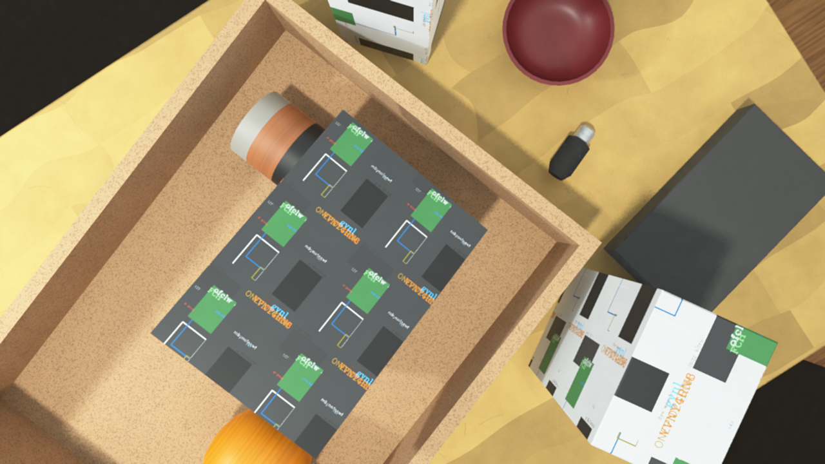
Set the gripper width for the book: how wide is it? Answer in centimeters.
12.7 cm
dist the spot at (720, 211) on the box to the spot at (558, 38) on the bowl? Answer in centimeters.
18.6 cm
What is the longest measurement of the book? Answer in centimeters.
18.6 cm
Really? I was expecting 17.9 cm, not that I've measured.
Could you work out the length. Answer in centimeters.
18.6 cm
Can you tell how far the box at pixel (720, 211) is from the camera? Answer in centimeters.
49.5 cm
